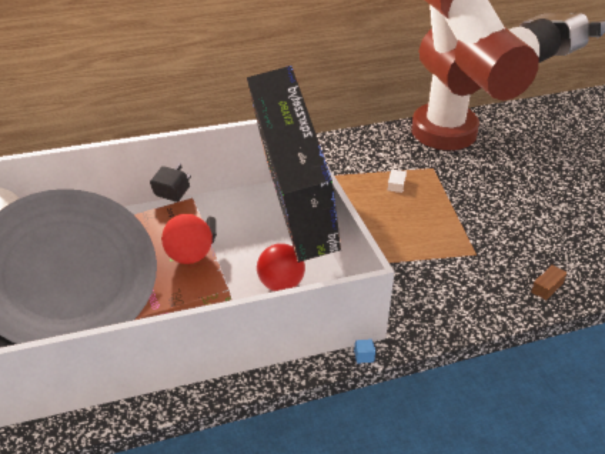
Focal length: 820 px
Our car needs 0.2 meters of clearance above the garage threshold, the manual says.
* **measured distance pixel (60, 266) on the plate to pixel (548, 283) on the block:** 0.674 meters.
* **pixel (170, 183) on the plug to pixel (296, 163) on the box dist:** 0.237 meters.
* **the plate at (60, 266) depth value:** 1.067 meters.
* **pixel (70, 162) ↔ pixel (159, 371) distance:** 0.4 meters.
